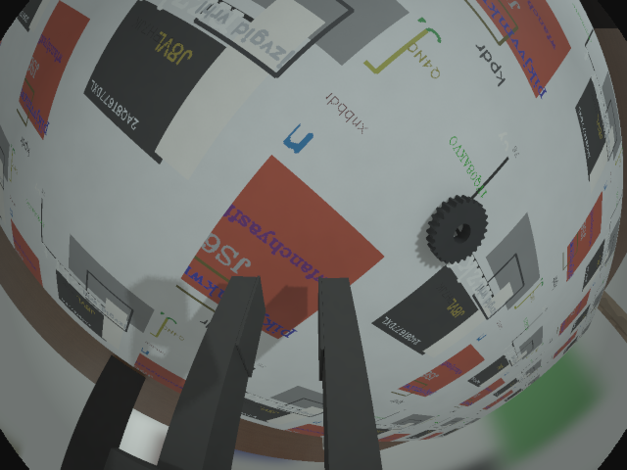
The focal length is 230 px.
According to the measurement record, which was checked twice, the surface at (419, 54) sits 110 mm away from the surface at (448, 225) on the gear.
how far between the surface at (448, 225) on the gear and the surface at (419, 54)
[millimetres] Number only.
110
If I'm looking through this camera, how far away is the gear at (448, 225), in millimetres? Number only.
133
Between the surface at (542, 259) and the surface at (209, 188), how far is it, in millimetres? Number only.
335
